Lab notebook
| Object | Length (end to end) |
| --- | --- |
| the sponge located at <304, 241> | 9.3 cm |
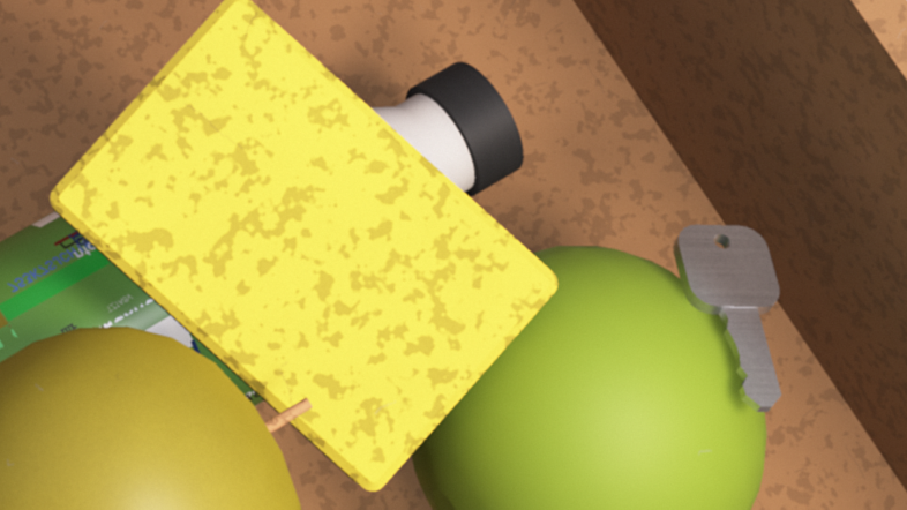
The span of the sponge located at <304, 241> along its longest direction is 9.3 cm.
